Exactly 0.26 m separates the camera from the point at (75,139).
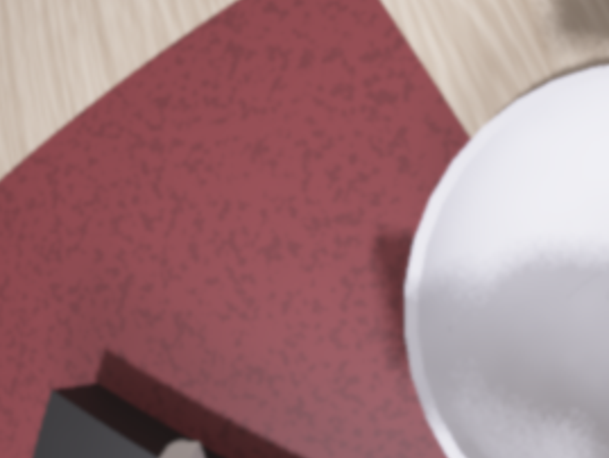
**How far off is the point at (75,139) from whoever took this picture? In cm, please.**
26

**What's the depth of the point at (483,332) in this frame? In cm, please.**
19.3

